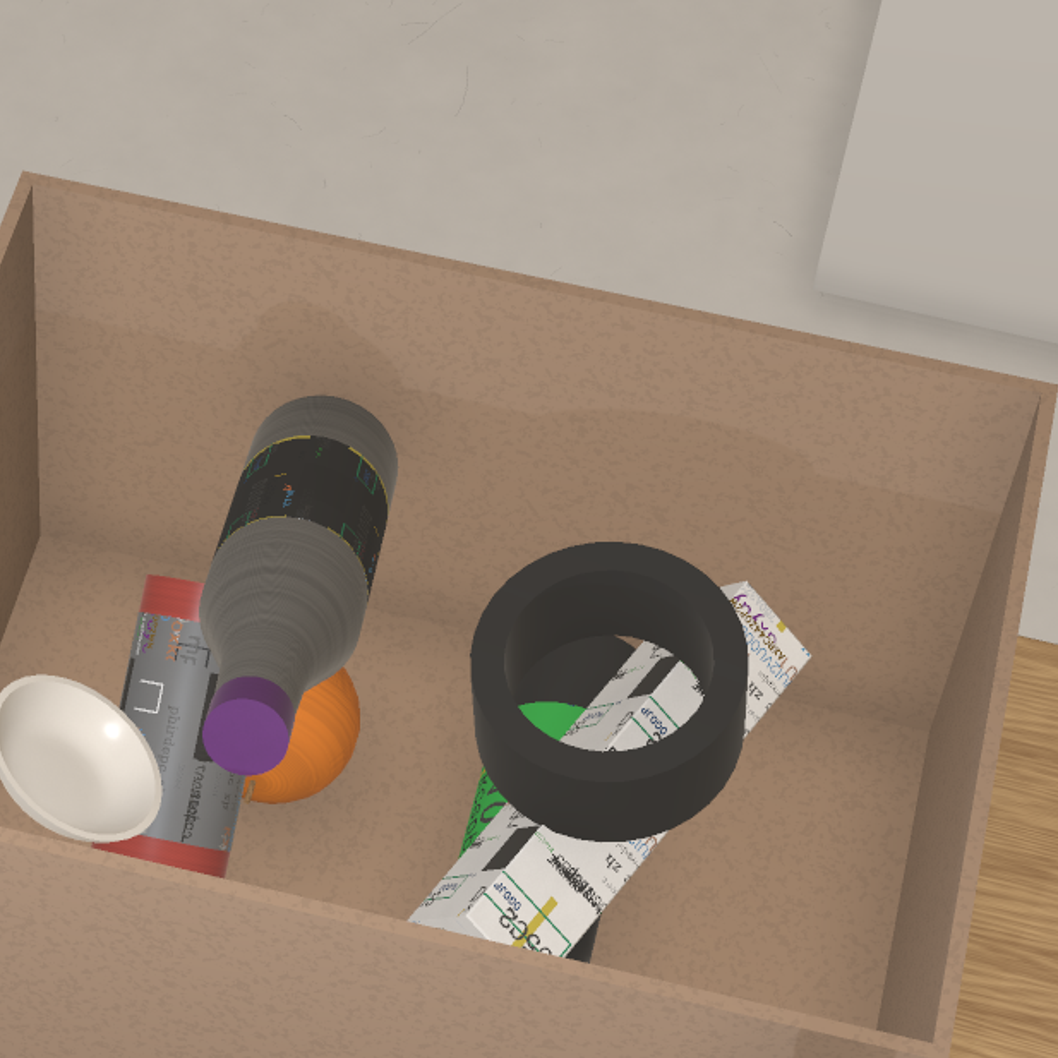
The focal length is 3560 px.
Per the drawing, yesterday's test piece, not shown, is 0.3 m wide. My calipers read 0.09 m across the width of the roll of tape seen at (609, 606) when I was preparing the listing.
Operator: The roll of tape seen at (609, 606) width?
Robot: 0.09 m.
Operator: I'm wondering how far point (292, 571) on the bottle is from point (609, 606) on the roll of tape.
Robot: 0.12 m.
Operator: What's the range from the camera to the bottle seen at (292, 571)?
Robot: 1.17 m.
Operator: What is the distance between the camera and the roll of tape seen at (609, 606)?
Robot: 1.22 m.
